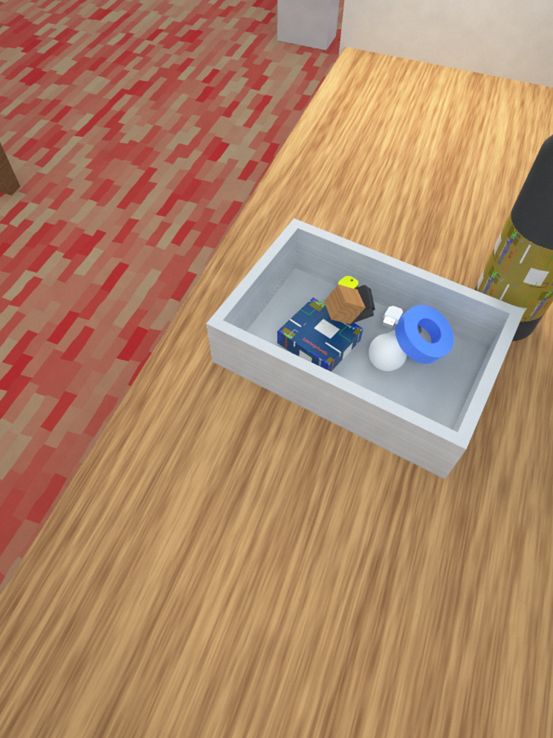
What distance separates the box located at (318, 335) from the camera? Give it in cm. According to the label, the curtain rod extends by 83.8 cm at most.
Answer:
Depth: 65 cm.
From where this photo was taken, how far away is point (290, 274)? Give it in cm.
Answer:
74 cm.
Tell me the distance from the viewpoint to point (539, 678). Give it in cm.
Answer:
Estimated at 48 cm.
